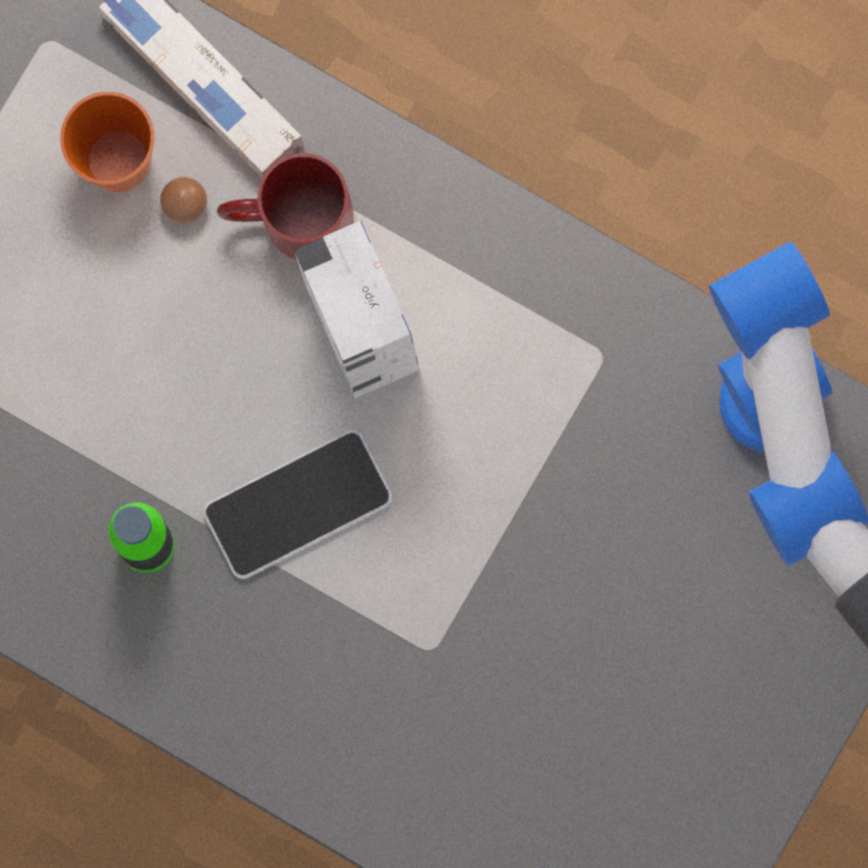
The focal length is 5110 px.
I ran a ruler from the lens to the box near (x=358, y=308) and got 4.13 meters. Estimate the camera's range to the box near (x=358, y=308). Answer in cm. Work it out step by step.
Depth = 413.0 cm, as given
Answer: 413.0 cm
